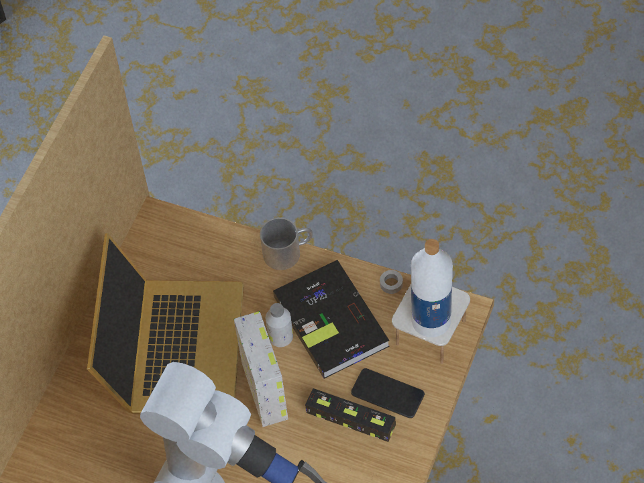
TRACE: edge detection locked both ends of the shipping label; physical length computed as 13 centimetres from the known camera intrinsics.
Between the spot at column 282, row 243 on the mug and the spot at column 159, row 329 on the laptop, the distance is 36 centimetres.
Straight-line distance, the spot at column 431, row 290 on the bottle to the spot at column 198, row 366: 60 centimetres.
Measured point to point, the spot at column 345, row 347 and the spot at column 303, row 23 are 166 centimetres apart.
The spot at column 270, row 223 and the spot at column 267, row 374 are 48 centimetres apart.
